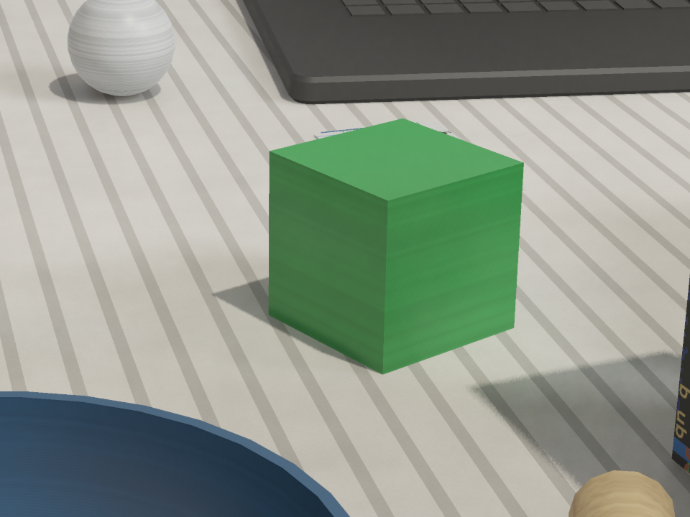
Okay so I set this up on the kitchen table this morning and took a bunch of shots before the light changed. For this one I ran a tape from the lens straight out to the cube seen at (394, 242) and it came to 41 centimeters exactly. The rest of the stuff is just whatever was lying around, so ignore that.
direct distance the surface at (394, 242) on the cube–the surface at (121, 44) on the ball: 21 centimeters
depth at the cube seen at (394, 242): 41 centimeters
